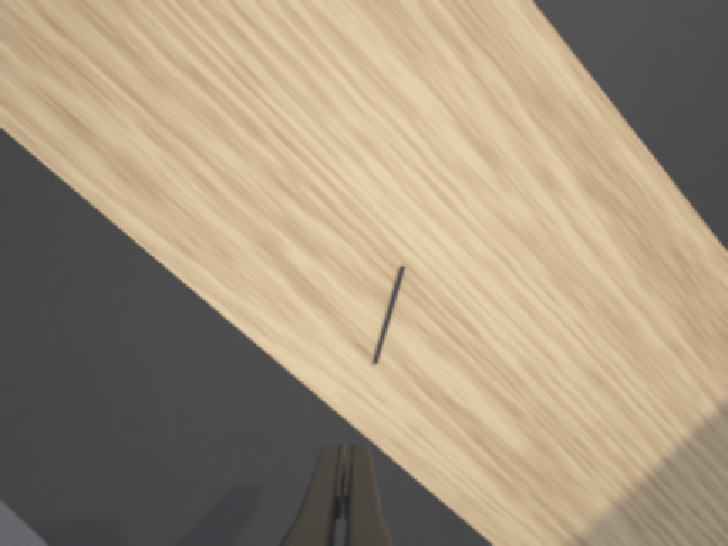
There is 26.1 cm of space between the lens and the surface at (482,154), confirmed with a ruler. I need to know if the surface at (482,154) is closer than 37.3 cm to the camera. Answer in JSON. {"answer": true}
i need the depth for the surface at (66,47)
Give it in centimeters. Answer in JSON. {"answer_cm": 24.8}
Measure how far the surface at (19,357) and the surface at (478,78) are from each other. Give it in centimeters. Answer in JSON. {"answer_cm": 38.1}
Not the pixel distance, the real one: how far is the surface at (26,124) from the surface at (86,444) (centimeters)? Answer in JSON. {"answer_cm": 24.6}
